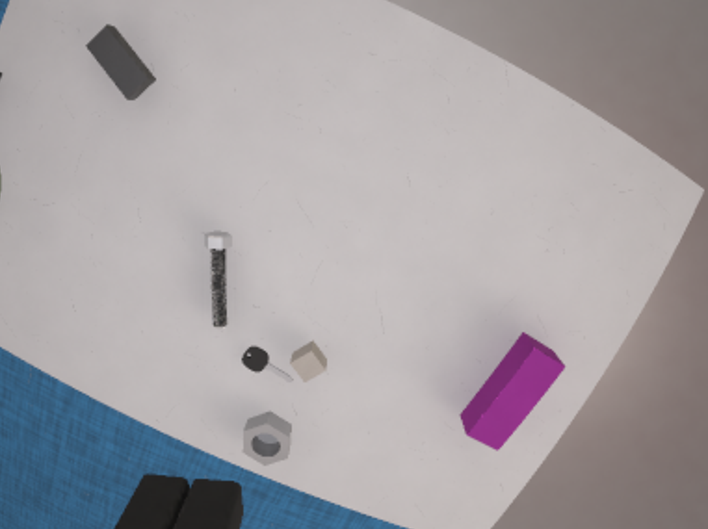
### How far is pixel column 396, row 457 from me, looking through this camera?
about 45.3 cm

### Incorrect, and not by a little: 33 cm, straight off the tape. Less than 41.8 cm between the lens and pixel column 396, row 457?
yes

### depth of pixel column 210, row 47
about 26.3 cm

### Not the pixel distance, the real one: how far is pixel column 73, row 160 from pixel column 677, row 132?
about 100.1 cm

